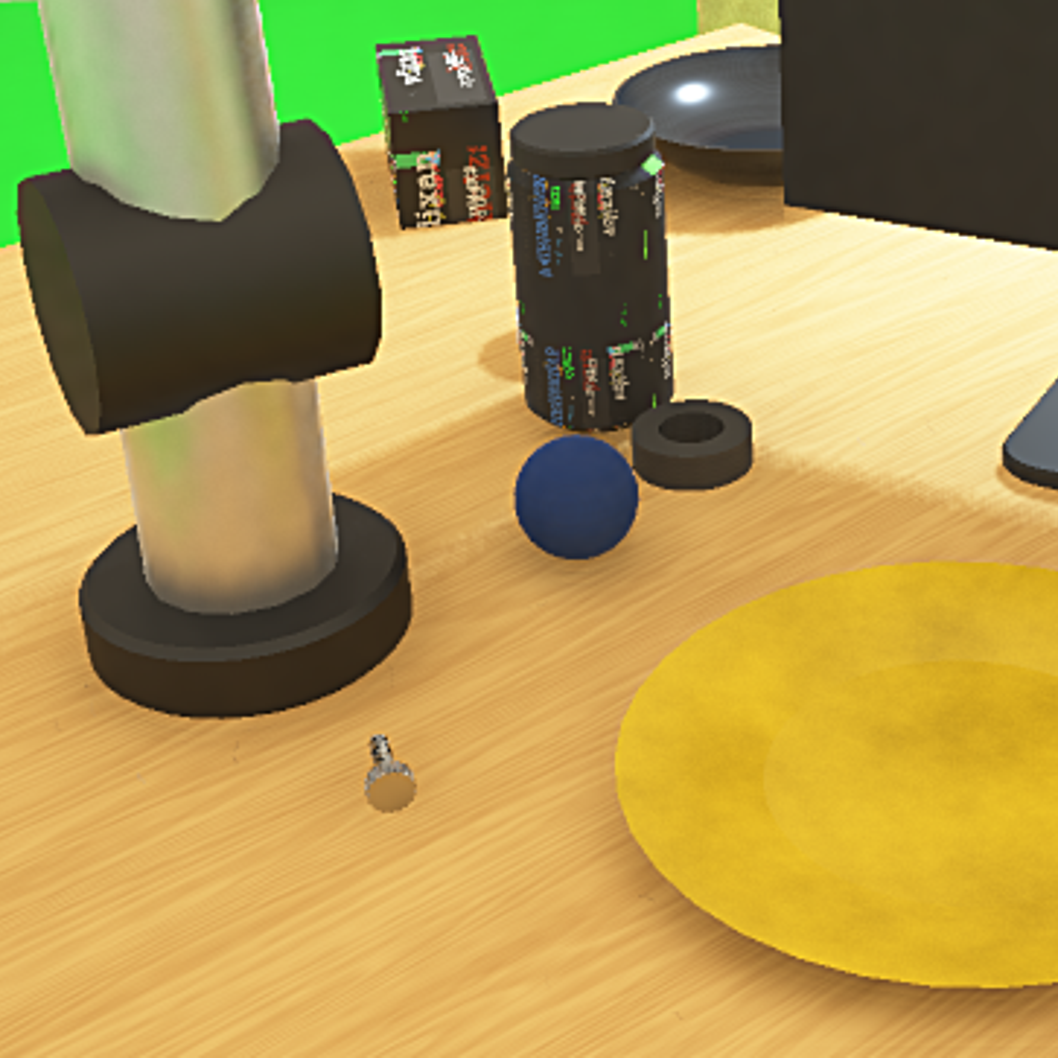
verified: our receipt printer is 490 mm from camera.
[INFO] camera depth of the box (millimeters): 1371
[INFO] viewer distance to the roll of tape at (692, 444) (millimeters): 1101
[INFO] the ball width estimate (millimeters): 55
